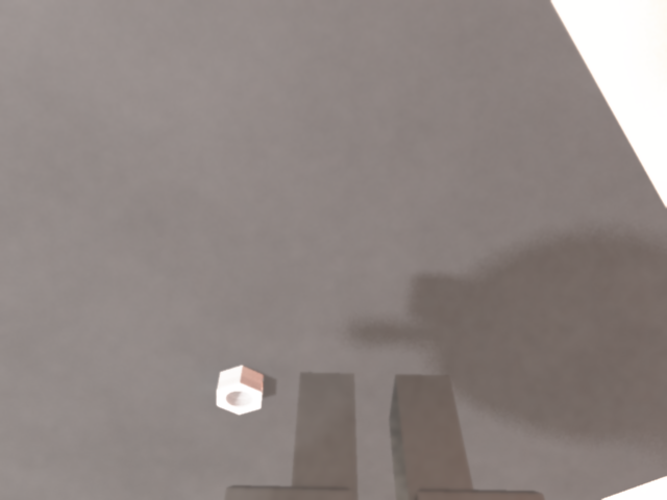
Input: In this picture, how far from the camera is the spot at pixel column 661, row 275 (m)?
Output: About 0.17 metres.
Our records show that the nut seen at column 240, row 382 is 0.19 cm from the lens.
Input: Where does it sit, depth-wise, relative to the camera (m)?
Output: Roughly 0.19 metres. The 0.19 cm figure must have the wrong number or unit.
